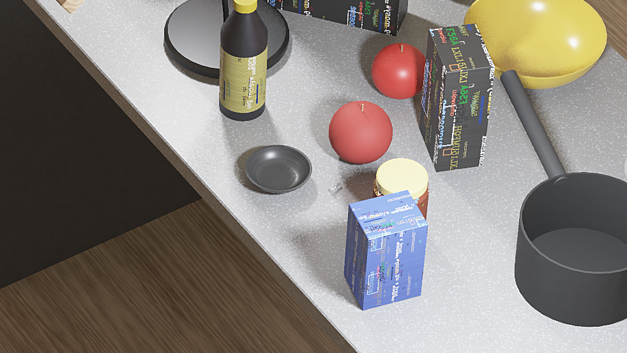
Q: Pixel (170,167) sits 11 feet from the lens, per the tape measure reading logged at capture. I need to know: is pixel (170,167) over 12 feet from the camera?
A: no
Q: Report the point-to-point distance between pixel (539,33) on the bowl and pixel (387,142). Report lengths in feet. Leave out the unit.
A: 0.9
